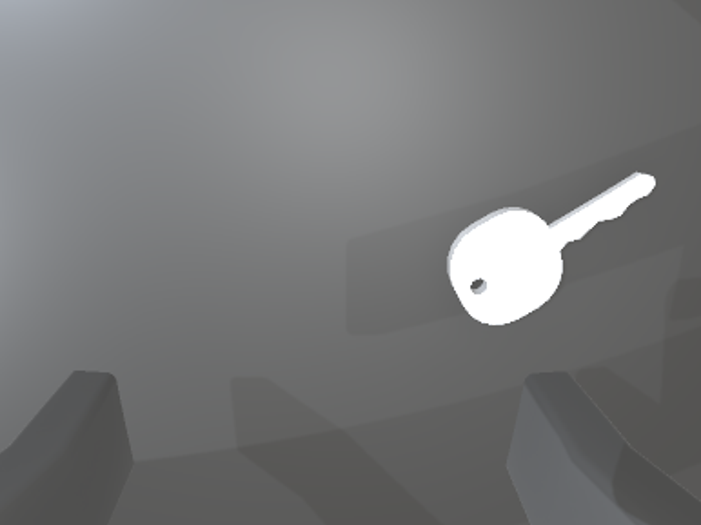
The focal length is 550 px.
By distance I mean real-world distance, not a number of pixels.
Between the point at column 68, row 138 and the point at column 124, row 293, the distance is 3.8 cm.
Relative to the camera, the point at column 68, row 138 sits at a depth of 10.8 cm.
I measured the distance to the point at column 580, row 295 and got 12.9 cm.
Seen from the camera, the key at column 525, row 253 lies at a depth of 12.1 cm.
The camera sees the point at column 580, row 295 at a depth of 12.9 cm.
